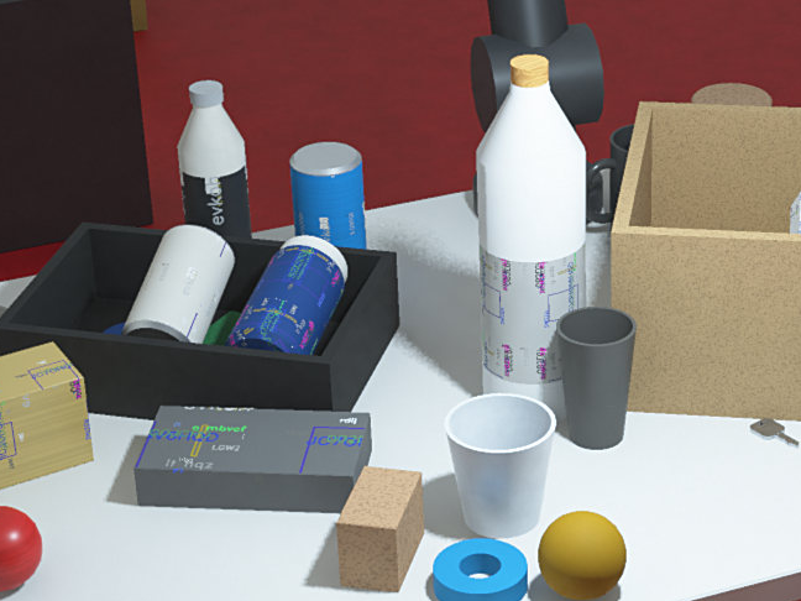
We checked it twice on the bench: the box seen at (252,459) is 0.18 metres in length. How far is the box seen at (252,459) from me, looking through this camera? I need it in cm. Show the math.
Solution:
Real size = 18.0 cm, as given
Edge pixels: (140, 456), (368, 463)
Size in pixels = sqrt((368 - 140)^2 + (463 - 456)^2) = 228 px
Focal length ≈ 2320 px
Depth = focal length * real size / size in pixels = 2320 * 18.0 / 228 = 183.2 cm
